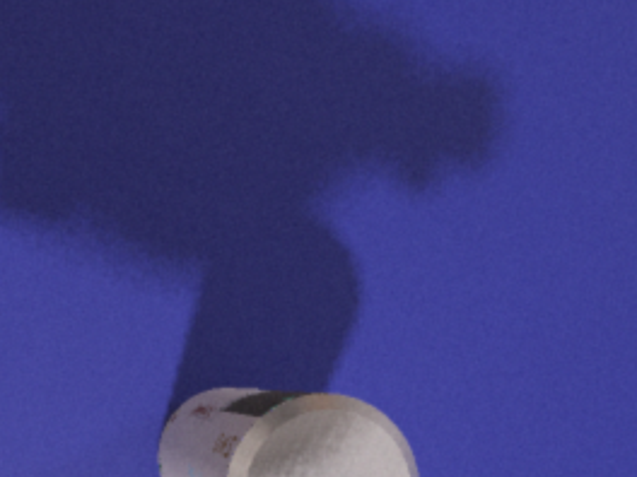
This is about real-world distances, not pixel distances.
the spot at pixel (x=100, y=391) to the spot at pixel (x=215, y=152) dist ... 103 millimetres.
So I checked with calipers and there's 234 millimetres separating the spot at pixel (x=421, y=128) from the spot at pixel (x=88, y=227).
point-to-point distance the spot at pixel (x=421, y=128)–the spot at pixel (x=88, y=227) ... 234 millimetres.
